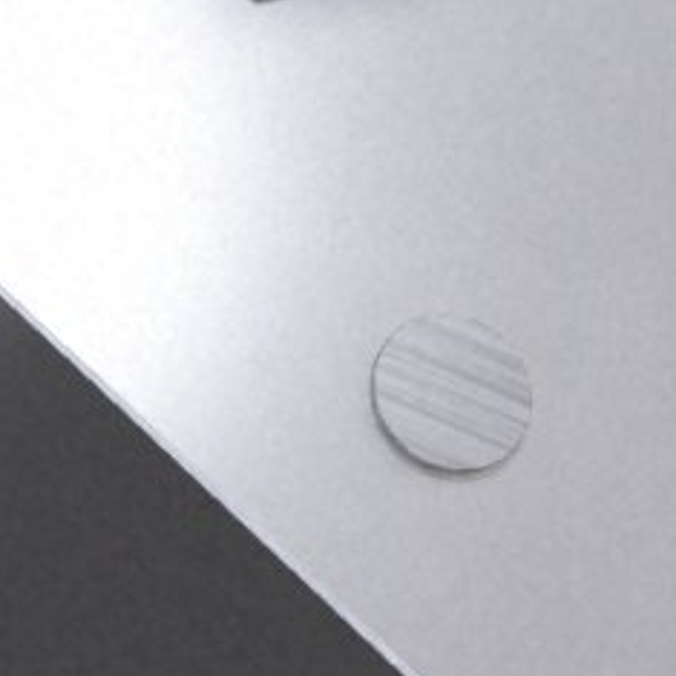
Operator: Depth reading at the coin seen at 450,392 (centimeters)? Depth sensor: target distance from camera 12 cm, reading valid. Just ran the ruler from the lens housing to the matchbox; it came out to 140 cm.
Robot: Using the given value, 12 cm.
